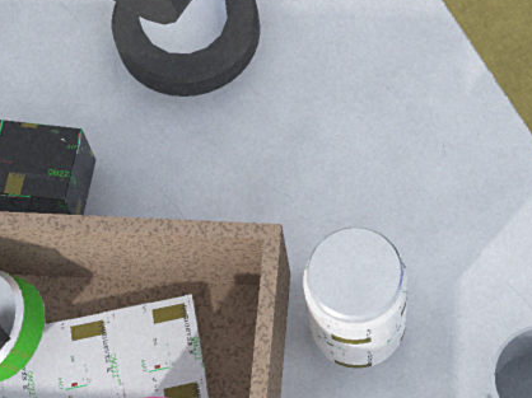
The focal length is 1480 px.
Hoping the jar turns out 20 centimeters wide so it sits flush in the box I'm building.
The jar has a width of 7.7 centimeters.
